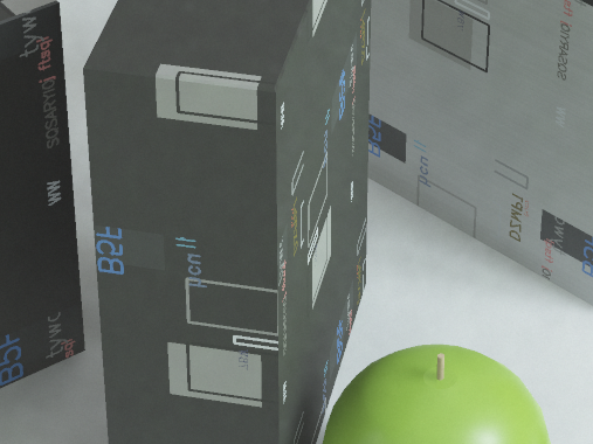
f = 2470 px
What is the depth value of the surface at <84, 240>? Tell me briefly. About 104.8cm.
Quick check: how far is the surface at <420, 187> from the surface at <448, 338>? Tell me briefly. About 8.7cm apart.
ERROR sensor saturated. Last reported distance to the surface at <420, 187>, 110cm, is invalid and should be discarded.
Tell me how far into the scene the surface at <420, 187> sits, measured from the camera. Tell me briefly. Maybe 105.8cm.
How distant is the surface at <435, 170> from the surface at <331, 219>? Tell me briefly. approx 14.1cm
